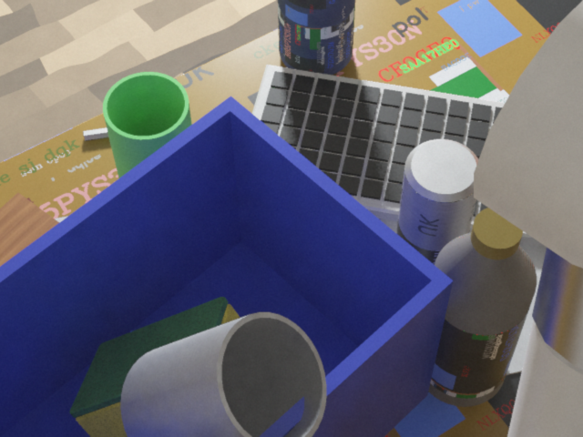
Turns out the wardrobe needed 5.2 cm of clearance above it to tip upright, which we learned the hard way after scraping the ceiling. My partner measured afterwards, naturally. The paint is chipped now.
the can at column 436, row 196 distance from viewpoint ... 76.9 cm
